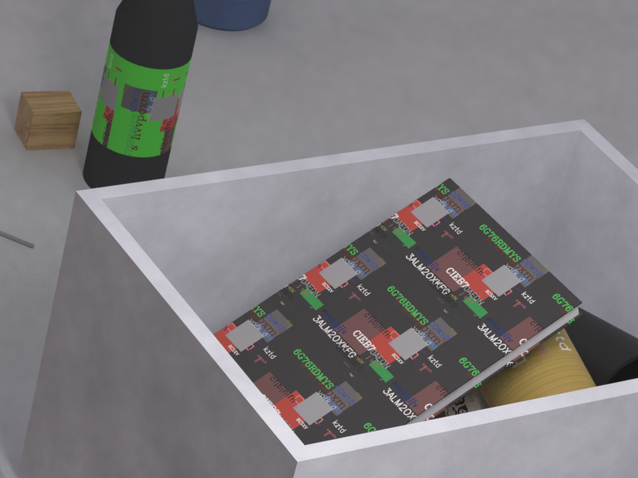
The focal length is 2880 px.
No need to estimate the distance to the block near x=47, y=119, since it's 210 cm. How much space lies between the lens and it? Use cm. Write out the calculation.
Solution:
Depth ≈ 210.0 cm (as stated)
So the depth is 210.0 cm.
